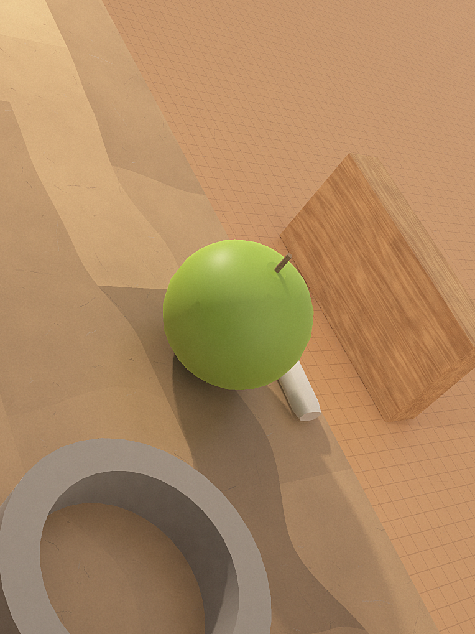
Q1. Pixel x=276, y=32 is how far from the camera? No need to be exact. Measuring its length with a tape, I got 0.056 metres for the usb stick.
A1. about 2.94 metres

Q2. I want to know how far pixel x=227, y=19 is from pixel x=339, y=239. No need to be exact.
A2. about 1.07 metres

